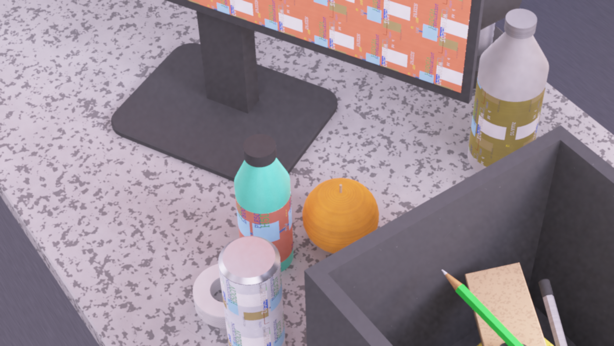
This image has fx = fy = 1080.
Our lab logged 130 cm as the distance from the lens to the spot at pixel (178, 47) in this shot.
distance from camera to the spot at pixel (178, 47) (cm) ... 130
